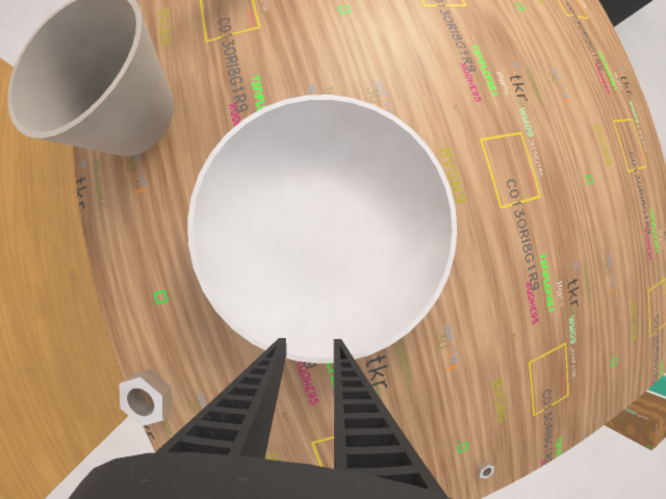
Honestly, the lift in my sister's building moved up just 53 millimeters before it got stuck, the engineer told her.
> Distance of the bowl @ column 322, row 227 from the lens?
about 207 millimeters
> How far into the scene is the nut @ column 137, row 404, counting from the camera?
about 190 millimeters
